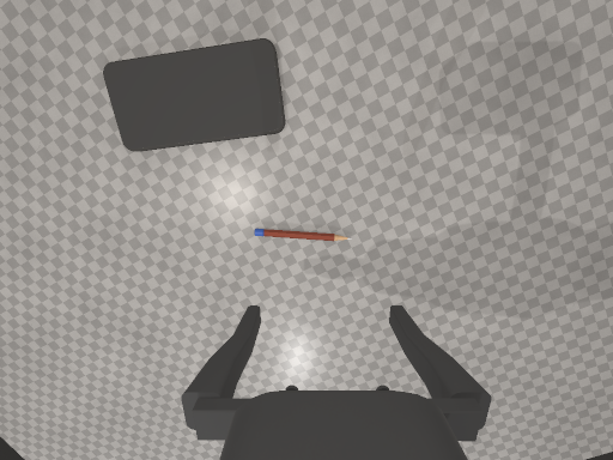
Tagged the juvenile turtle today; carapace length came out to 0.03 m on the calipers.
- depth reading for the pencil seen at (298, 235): 0.23 m
